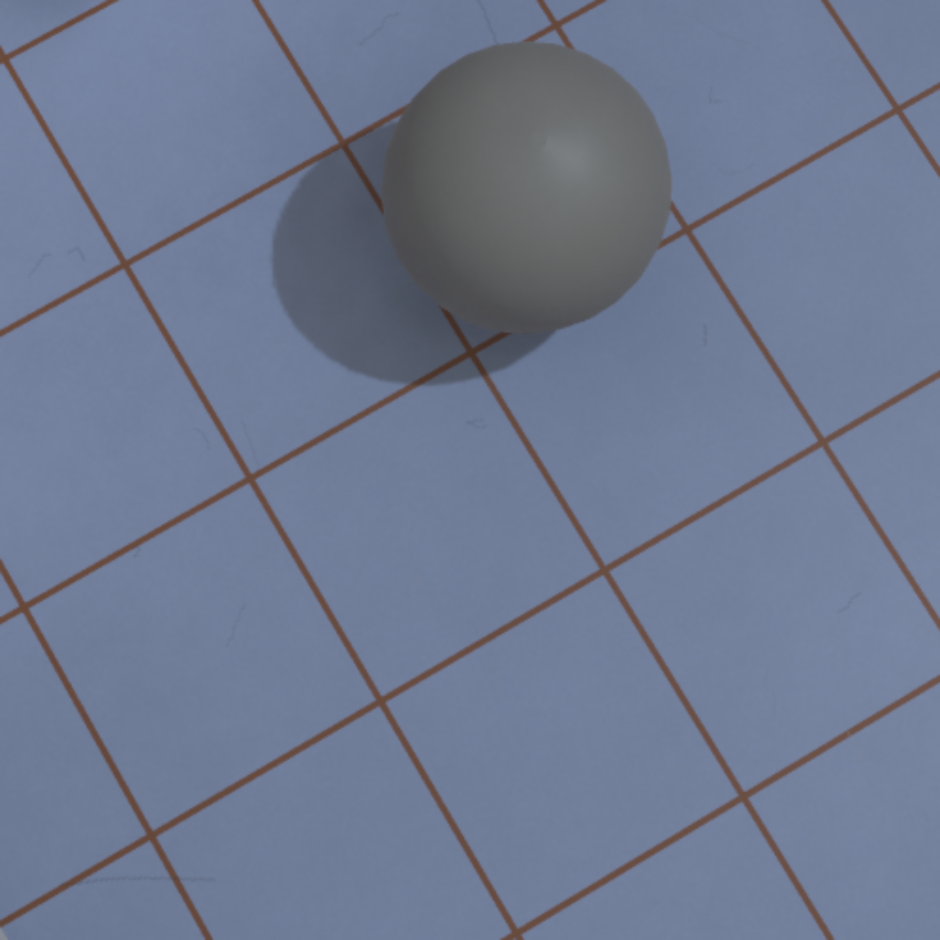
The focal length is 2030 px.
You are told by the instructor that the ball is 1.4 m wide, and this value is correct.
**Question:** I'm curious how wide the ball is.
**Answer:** 1.4 m can't be right. It looks like about 1.4 in.

